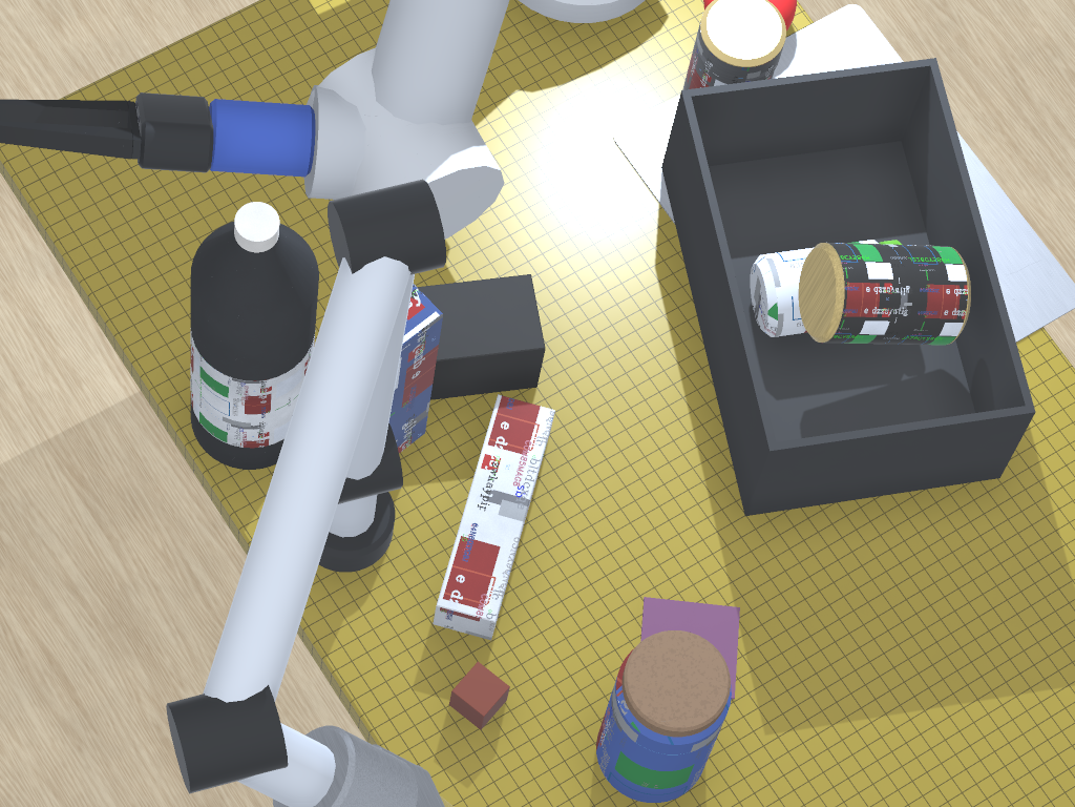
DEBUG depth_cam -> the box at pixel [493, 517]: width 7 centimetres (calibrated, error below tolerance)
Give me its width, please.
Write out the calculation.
Physical size ≈ 7.0 cm (from the question)
So the width is 7.0 cm.
